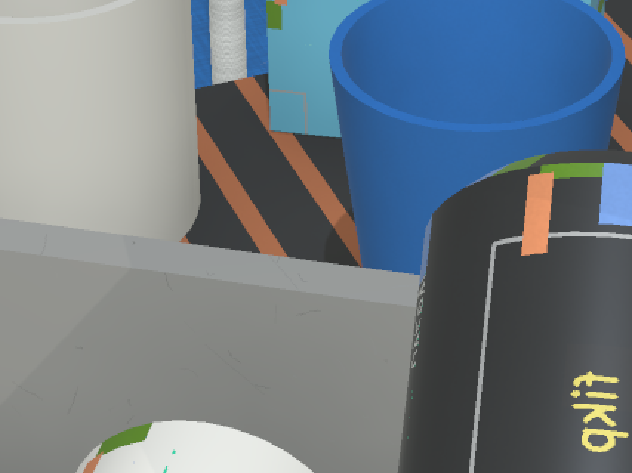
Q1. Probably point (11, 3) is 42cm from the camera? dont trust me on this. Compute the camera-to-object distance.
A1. Roughly 75.1cm.

